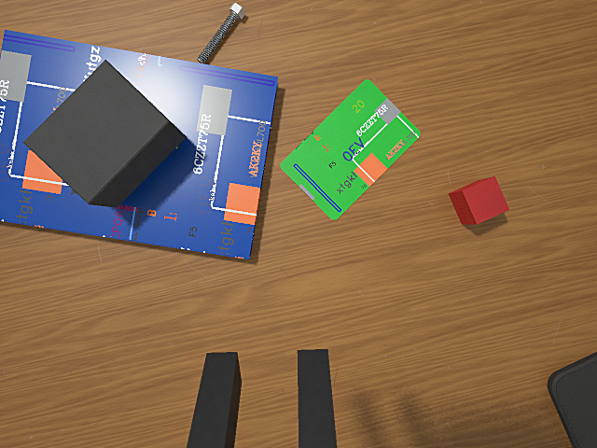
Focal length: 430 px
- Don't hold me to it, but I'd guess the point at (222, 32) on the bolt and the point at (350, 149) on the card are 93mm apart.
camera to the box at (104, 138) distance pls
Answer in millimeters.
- Approx. 235mm.
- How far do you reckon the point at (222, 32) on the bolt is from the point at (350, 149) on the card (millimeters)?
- Approx. 115mm.
